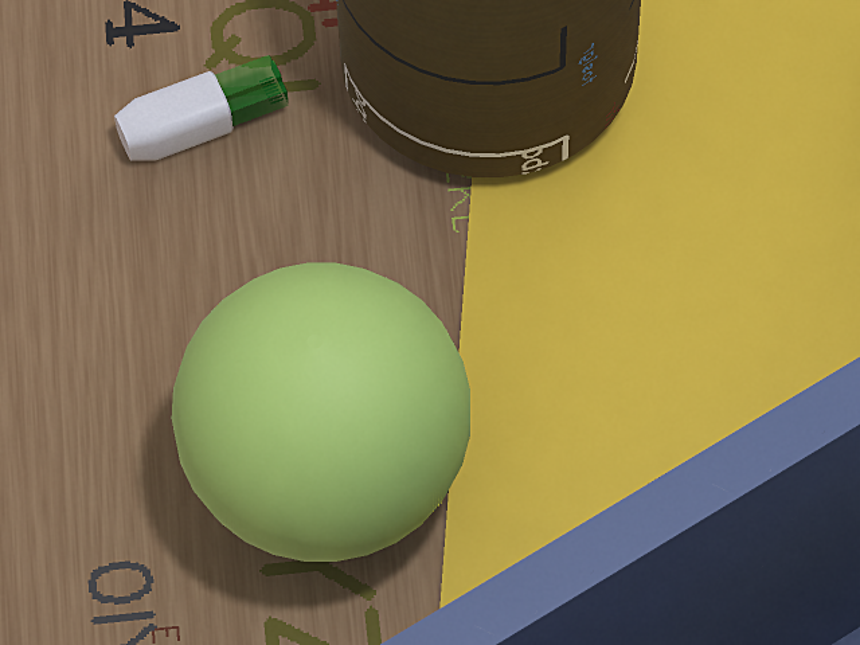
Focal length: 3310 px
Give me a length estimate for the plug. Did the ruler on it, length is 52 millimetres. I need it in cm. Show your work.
Real size ≈ 5.2 cm (your figure)
No estimate is needed, so the answer is 5.2 cm.
